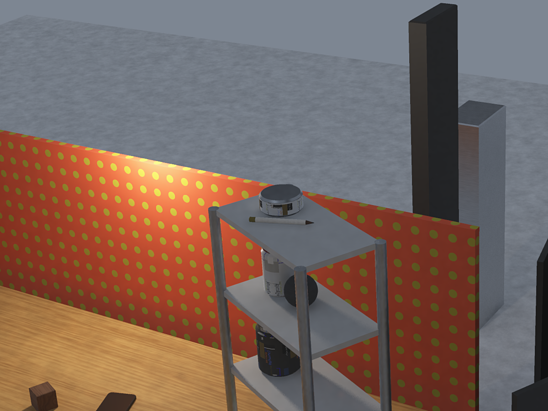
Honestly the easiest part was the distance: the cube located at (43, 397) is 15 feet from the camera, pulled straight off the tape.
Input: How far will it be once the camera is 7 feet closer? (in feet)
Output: 8 feet.
